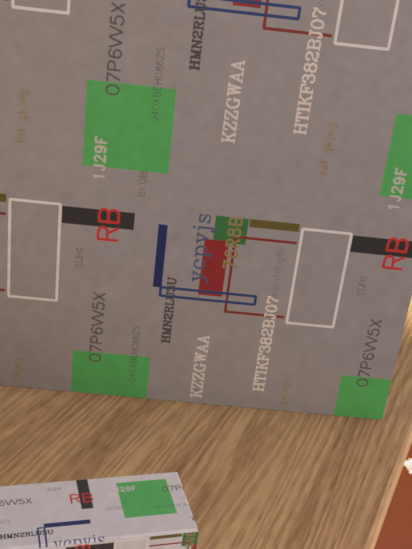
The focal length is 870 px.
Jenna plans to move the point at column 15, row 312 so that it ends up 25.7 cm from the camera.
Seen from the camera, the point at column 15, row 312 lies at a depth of 42.9 cm.
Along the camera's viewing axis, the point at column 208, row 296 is 42.6 cm out.
